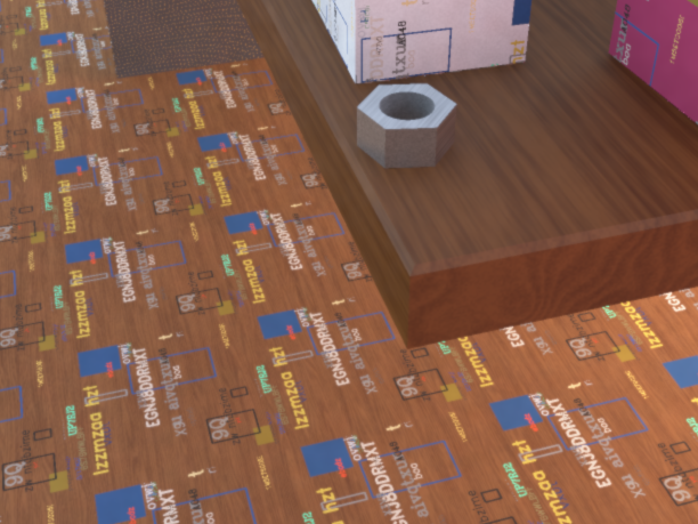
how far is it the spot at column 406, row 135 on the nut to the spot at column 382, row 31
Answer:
5.3 cm
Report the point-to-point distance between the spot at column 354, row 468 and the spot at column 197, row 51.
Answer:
120.1 cm
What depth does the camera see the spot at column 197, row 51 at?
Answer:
223.9 cm
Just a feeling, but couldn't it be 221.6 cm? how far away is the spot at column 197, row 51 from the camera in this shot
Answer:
223.9 cm
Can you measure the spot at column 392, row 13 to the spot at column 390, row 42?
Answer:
1 cm
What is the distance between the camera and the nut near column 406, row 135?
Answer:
28.8 cm
